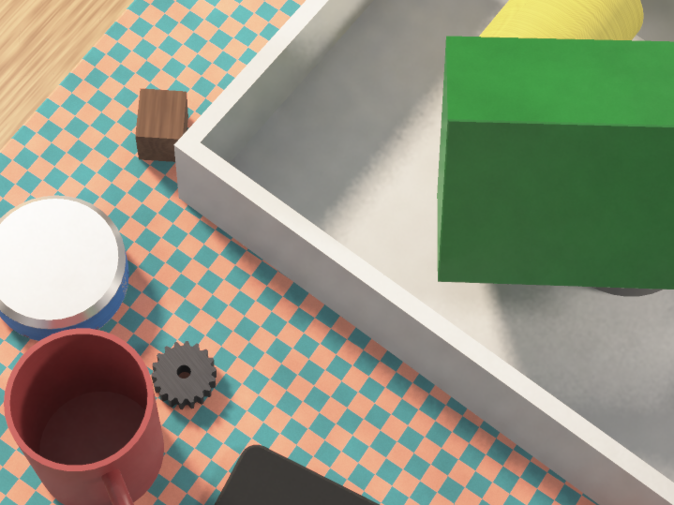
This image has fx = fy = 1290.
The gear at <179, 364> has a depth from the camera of 76.5 cm.
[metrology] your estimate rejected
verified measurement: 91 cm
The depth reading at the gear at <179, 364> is 91 cm.
